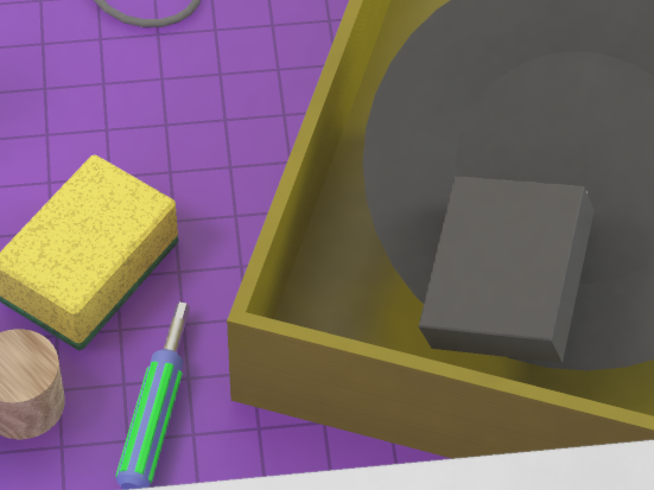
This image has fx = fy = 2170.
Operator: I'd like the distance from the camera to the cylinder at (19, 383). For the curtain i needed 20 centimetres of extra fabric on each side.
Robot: Roughly 106.3 centimetres.
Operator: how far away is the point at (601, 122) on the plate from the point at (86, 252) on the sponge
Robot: Roughly 27.1 centimetres.
